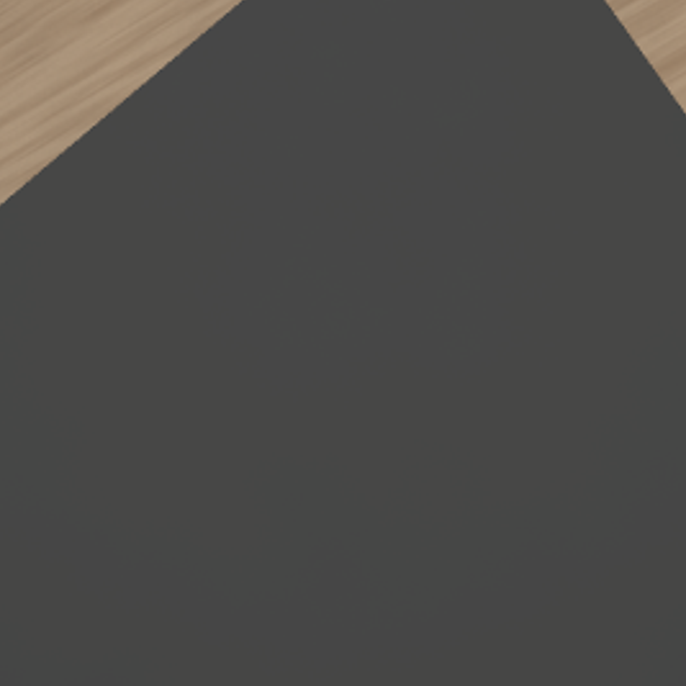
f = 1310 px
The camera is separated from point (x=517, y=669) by 26.5cm.
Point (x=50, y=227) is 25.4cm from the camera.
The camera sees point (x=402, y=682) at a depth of 26.6cm.
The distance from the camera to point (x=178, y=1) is 24.9cm.
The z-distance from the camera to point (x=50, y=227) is 25.4cm.
